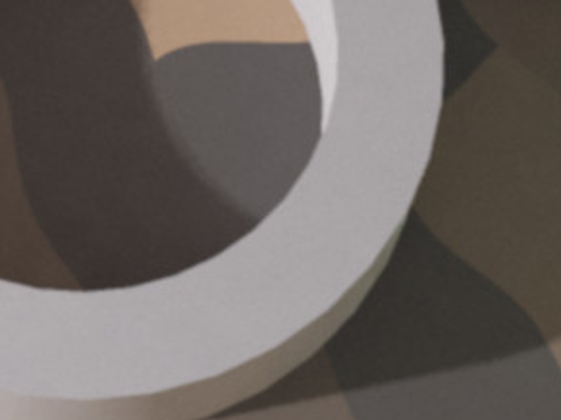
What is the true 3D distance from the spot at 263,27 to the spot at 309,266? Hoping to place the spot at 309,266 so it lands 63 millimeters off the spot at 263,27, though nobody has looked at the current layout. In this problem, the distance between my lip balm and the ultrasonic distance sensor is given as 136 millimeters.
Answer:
about 53 millimeters
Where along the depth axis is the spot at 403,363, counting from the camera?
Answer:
about 381 millimeters
